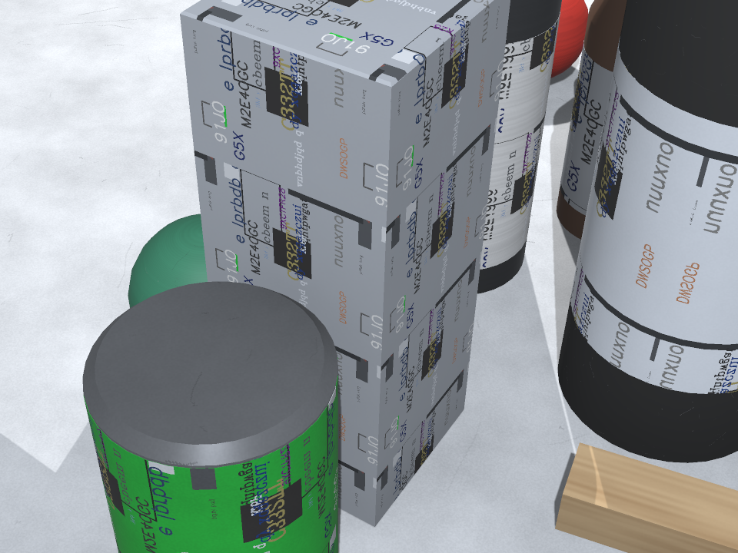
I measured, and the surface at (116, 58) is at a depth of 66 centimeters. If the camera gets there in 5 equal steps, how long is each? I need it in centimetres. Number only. 13.2
